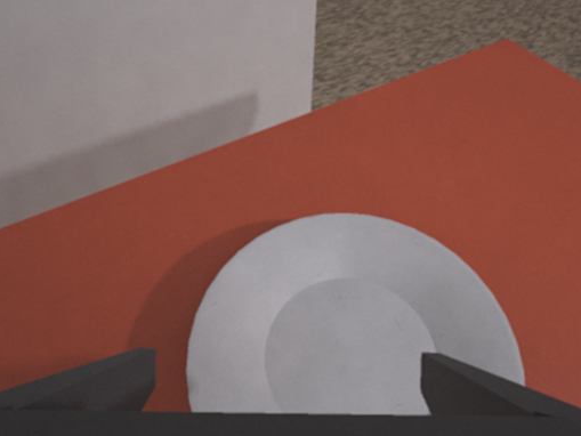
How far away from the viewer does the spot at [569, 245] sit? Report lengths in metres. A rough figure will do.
0.24 m.

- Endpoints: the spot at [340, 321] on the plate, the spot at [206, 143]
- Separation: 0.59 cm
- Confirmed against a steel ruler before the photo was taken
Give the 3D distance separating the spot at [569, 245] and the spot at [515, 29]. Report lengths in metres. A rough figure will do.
2.06 m.

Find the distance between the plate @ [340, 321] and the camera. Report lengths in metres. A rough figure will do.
0.21 m.

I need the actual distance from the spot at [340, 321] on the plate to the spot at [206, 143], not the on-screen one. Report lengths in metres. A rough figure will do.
About 0.59 m, going by the photo. Is 0.59 cm a typo?

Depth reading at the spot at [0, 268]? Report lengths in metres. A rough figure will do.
0.23 m.

